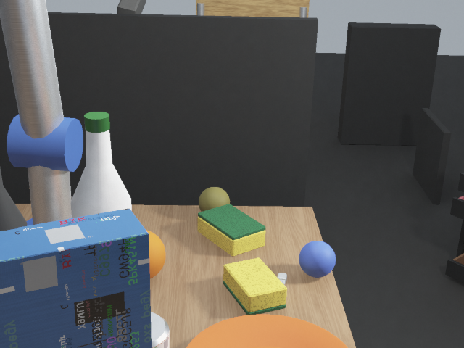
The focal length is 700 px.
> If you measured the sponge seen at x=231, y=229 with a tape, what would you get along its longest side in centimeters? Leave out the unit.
11.7
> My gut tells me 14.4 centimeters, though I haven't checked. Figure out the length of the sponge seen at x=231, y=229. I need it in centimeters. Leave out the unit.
11.7
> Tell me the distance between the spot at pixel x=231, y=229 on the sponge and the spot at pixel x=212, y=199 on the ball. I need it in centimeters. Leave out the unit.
10.1
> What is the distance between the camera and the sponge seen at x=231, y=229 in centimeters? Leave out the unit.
115
